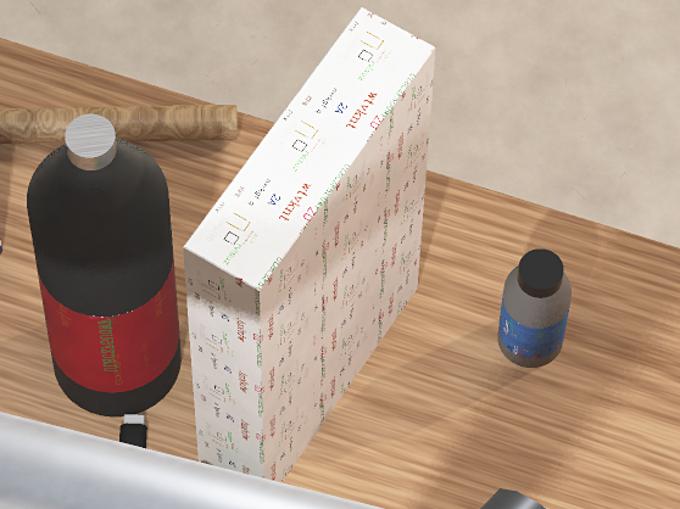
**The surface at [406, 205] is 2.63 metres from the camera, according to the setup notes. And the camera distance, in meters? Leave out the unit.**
2.63

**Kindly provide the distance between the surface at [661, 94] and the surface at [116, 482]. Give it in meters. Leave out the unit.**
2.05

